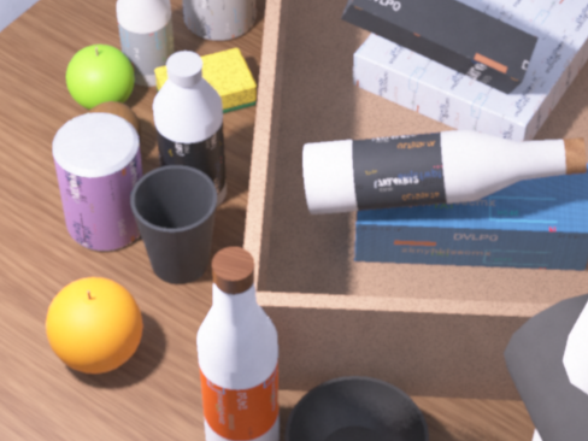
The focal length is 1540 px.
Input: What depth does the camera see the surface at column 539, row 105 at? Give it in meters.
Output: 1.437
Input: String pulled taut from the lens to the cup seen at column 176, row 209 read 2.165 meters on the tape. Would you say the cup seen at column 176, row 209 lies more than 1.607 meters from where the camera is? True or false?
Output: true
